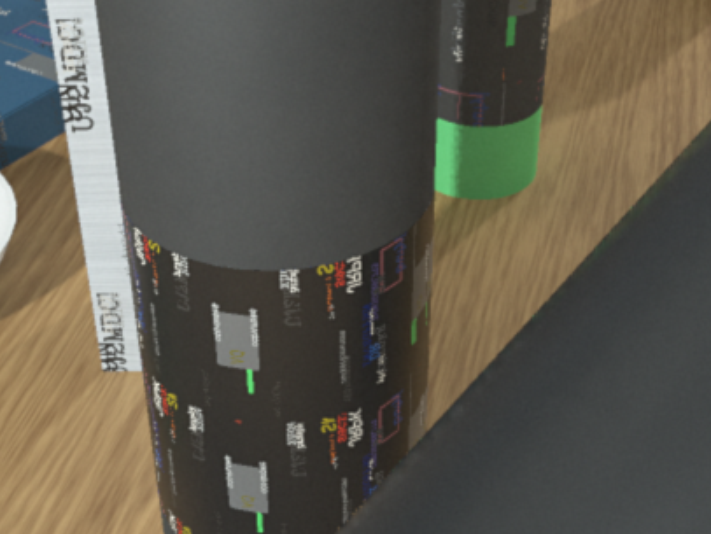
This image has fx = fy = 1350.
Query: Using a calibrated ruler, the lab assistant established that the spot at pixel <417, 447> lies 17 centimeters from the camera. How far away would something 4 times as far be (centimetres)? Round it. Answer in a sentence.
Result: That comes to 68 centimeters.
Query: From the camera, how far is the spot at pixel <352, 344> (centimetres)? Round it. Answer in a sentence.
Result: The depth of the spot at pixel <352, 344> is 38 centimeters.
